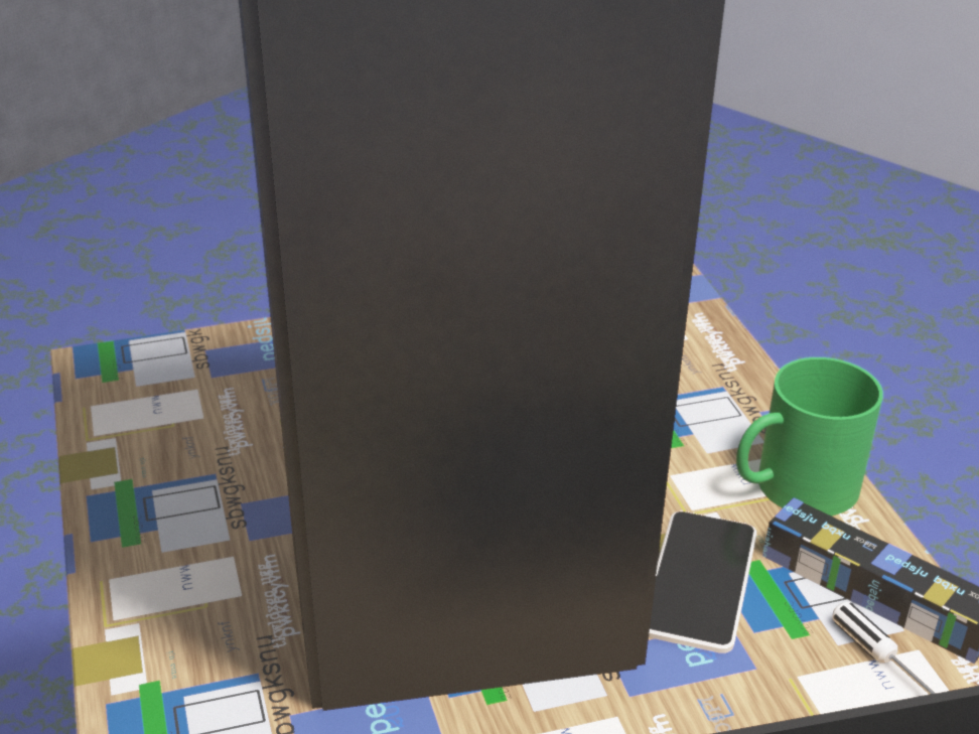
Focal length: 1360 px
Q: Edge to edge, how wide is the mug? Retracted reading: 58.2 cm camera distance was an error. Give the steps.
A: Depth: about 112.9 cm
Edges: (755, 421), (870, 447)
Size in pixels = sqrt((870 - 755)^2 + (447 - 421)^2) = 118 px
Real size = depth * size in pixels / focal length = 112.9 * 118 / 1360 = 9.8 cm
